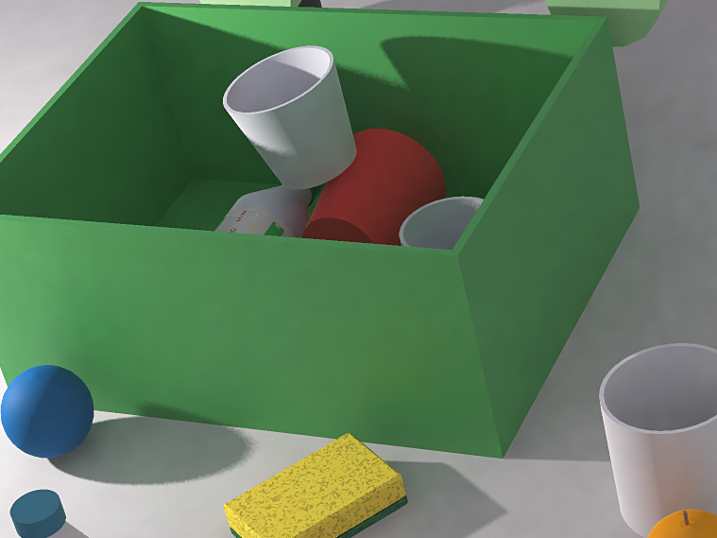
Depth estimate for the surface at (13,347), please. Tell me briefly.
The surface at (13,347) sits 1.75 metres from the camera.
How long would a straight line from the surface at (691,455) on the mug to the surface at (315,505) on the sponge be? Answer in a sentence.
In the real scene, the surface at (691,455) on the mug and the surface at (315,505) on the sponge are separated by 0.26 metres, point to point.
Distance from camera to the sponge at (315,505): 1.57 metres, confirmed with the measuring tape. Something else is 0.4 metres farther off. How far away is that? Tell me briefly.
It works out to 1.97 metres.
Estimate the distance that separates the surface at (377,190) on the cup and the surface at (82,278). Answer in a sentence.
The 3D distance between the surface at (377,190) on the cup and the surface at (82,278) comes to 0.24 metres.
